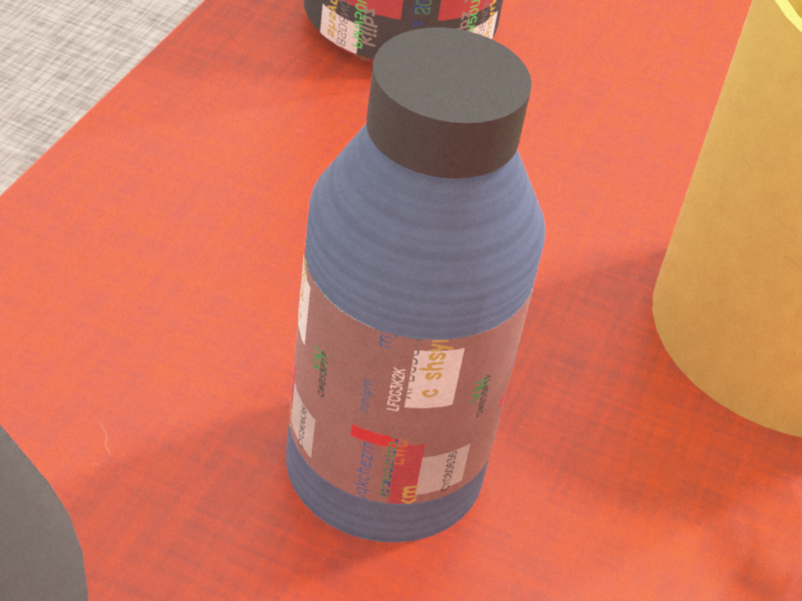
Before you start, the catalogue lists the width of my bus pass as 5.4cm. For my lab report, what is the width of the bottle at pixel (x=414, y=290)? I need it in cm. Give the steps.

Distance from the camera: about 28.7 cm
Edges: (302, 273), (531, 297)
Span in the image = sqrt((531 - 302)^2 + (297 - 273)^2) = 230 px
Focal length: about 1400 px
Real span = distance from the camera * span in the image / focal length = 28.7 * 230 / 1400 = 4.7 cm
